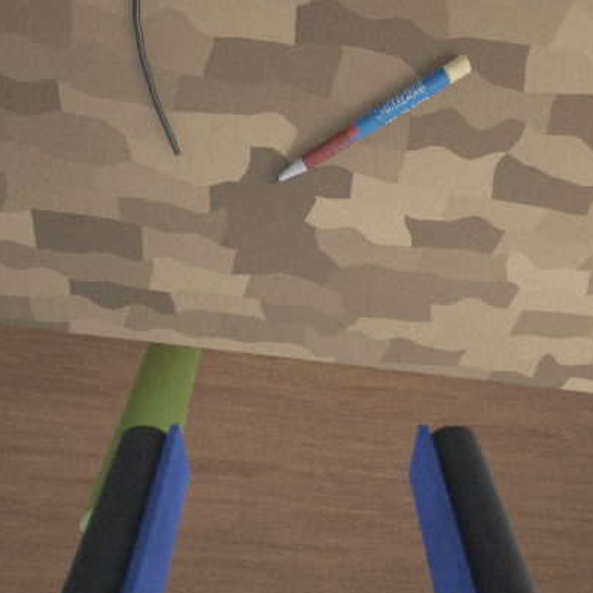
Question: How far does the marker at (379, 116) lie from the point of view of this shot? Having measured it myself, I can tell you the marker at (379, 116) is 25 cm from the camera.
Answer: 25 cm

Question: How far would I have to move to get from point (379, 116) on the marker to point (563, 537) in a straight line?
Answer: about 141.3 cm

